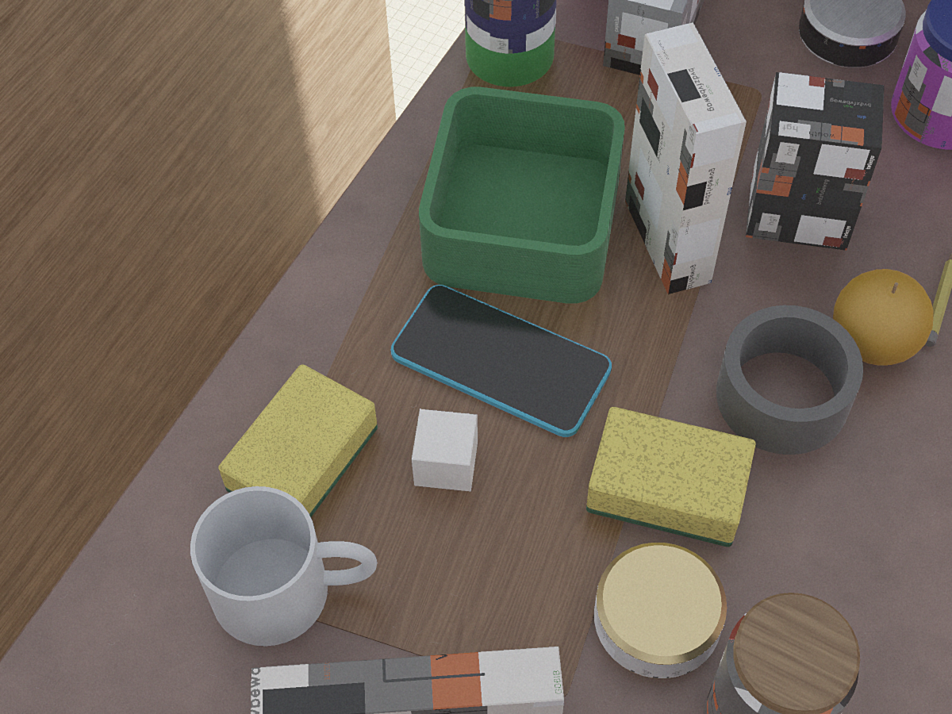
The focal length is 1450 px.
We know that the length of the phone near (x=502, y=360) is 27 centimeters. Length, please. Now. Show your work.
Actual span: about 27.0 cm, as given
No estimate is needed, so the answer is 27.0 cm.
